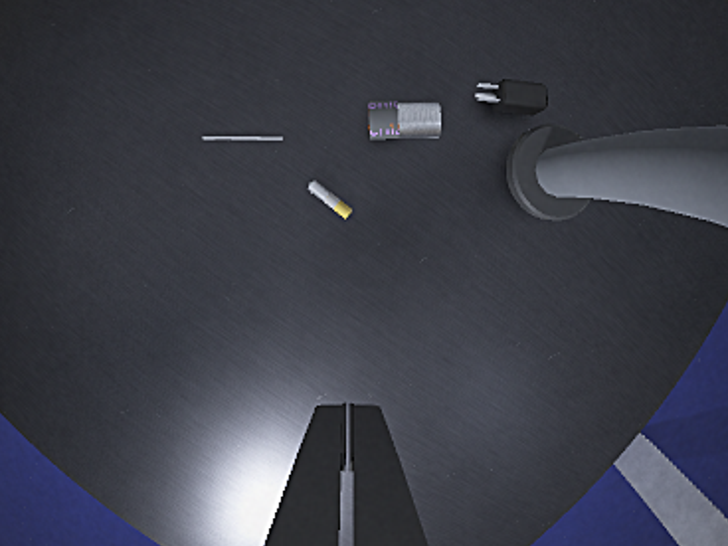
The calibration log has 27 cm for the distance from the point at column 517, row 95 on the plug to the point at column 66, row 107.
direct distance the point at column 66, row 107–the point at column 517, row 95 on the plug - 27 cm
